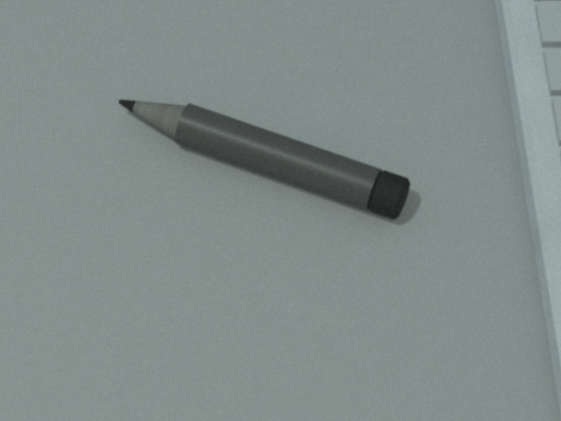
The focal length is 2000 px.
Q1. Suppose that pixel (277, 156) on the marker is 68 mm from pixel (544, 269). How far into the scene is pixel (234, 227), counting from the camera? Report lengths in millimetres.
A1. 471 mm.

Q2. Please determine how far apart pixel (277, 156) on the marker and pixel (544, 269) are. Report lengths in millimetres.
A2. It comes to 68 mm.

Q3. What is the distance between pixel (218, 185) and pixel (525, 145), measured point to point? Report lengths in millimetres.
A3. It comes to 74 mm.

